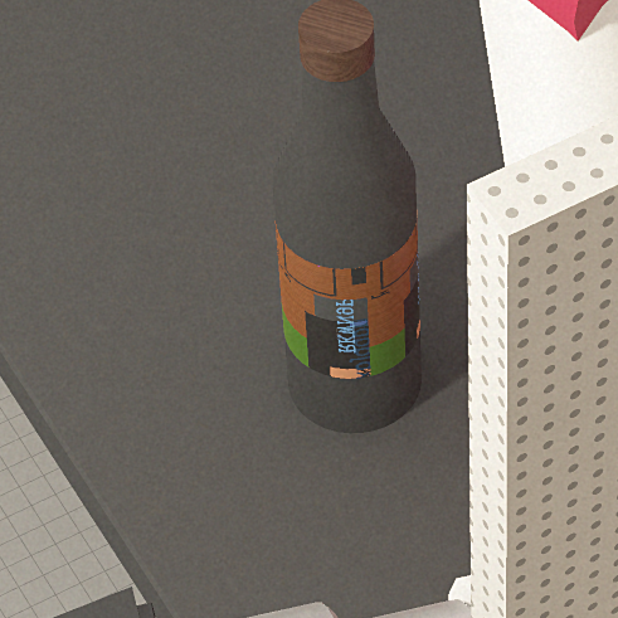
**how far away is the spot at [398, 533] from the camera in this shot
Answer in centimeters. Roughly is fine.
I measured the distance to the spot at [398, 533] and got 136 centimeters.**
136 centimeters.

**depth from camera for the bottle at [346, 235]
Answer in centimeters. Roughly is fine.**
129 centimeters.

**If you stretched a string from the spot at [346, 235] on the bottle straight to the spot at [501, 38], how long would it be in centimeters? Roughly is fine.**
22 centimeters.

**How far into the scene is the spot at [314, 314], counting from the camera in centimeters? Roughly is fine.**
134 centimeters.

